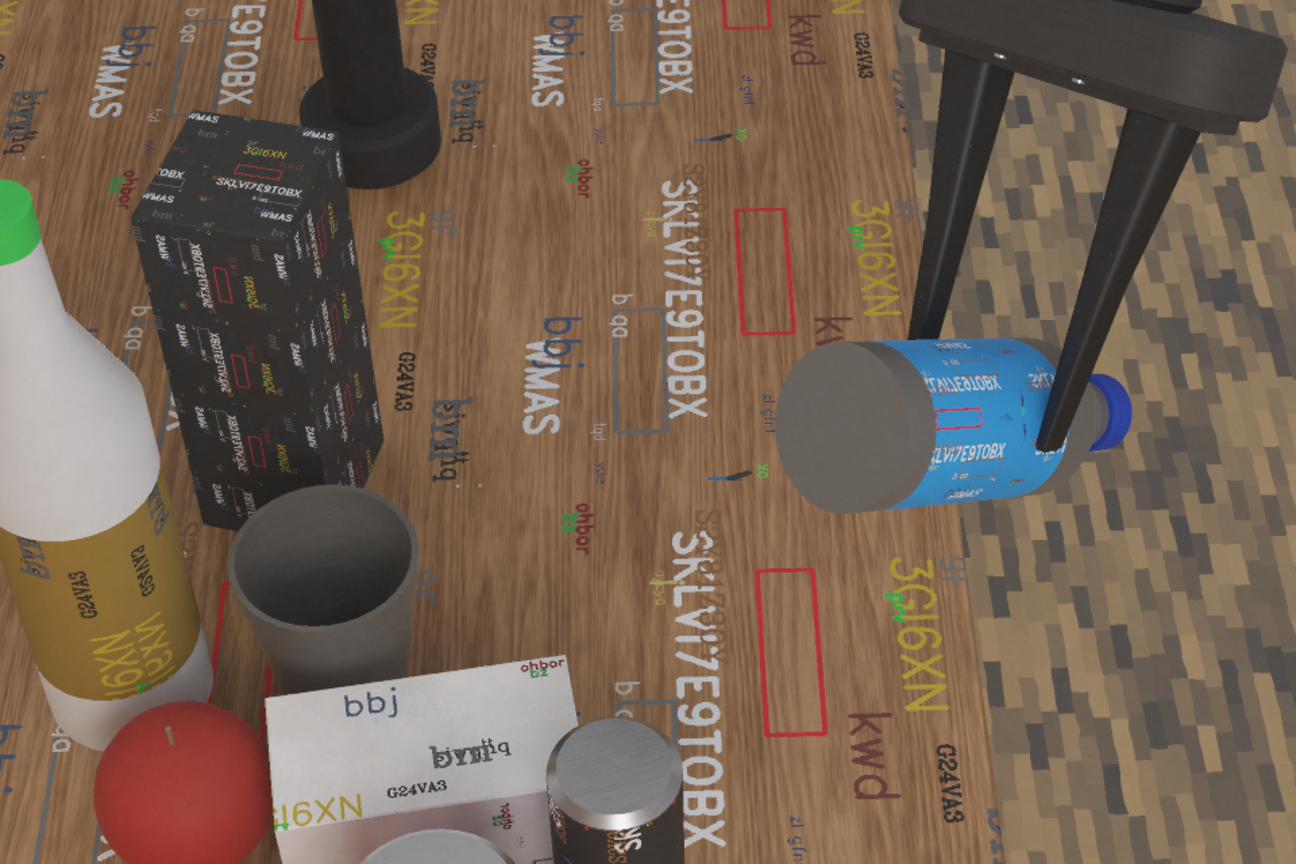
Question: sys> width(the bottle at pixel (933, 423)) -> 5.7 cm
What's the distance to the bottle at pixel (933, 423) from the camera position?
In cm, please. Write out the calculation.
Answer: Actual span ≈ 5.7 cm (as stated)
Opposite edges: (950, 339), (956, 502)
Span in the image = sqrt((956 - 950)^2 + (502 - 339)^2) = 163 px
Focal length ≈ 2440 px
Depth = focal length * actual span / span in the image = 2440 * 5.7 / 163 = 85.3 cm
